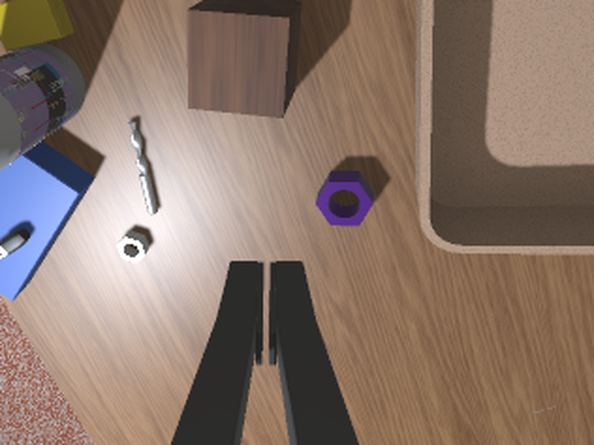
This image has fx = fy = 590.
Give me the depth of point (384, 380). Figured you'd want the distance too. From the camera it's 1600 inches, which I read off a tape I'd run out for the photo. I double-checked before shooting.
About 18.7 inches, going by the photo. Is 1600 inches a typo?

